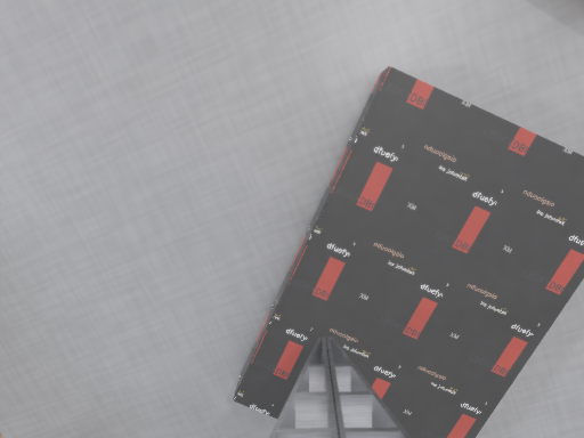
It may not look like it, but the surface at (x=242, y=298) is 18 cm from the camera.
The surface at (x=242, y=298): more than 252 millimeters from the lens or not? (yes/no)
No.
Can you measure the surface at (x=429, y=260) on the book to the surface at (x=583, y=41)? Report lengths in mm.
104 millimeters.
